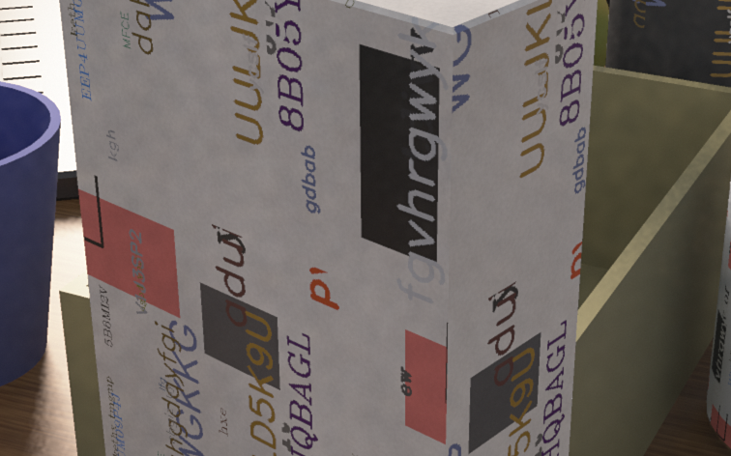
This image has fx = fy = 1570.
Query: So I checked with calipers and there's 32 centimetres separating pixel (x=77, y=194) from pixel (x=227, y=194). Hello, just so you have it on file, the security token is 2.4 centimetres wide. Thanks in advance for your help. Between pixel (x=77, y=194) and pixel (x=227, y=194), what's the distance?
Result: 32 centimetres
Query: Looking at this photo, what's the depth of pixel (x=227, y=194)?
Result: 27.5 centimetres
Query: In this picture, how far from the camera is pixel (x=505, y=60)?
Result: 23.9 centimetres
